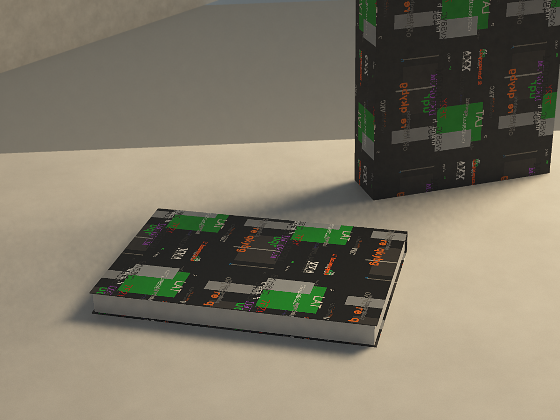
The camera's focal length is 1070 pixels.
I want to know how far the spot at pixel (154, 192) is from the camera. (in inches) 42.7 in
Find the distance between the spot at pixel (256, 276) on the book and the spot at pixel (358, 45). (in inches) 10.8 in
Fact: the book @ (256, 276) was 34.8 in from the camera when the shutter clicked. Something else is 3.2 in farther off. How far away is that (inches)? 38 in
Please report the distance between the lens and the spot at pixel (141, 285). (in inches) 34.5 in
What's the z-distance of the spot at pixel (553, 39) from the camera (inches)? 40.9 in
